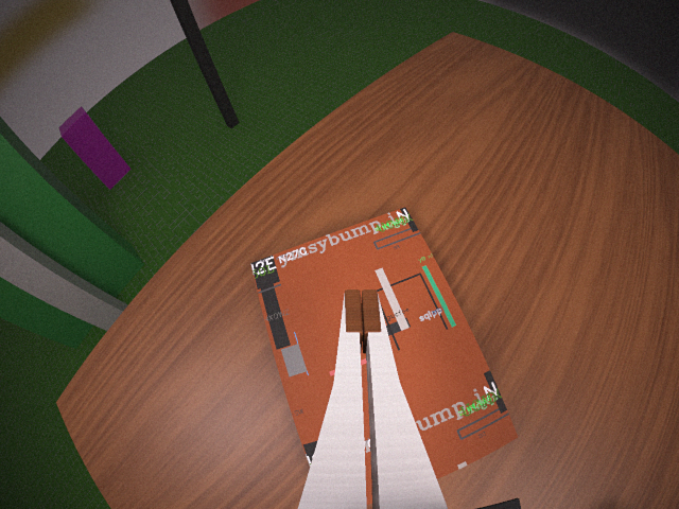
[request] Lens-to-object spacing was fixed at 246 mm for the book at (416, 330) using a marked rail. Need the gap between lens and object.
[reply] 246 mm.
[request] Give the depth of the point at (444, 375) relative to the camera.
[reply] 225 mm.
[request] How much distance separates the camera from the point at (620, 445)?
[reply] 171 mm.
